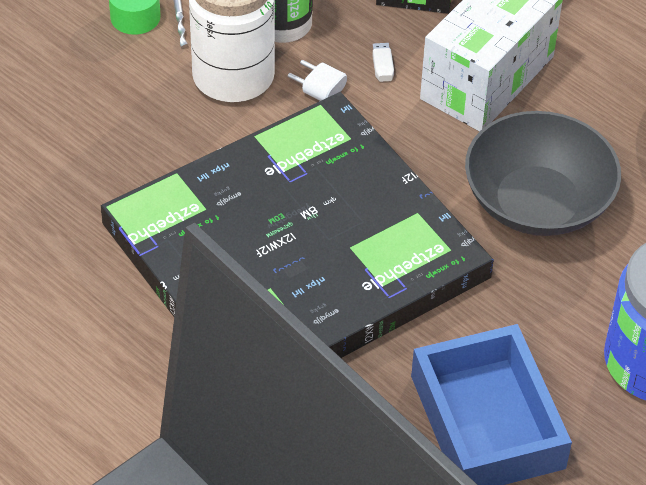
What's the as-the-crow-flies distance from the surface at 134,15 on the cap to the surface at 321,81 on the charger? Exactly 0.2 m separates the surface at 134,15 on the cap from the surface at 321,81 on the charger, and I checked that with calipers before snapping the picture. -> I'll go with the given 0.2 m.
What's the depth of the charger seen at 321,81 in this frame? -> The camera is 1.9 m from the charger seen at 321,81.
